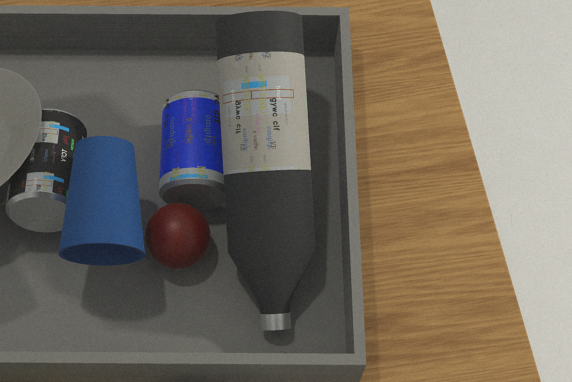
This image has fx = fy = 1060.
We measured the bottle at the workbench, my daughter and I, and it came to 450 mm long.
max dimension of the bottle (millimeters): 450
